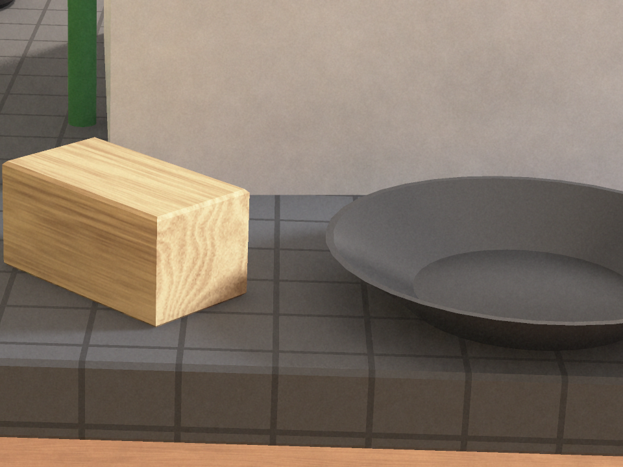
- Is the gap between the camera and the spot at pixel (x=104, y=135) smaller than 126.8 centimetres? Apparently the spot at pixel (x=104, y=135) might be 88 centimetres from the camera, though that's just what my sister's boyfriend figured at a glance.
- Yep
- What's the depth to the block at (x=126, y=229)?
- Around 70.6 centimetres.
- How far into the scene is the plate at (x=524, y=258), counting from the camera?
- Close to 77.7 centimetres.
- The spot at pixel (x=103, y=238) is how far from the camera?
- 71.5 centimetres from the camera.
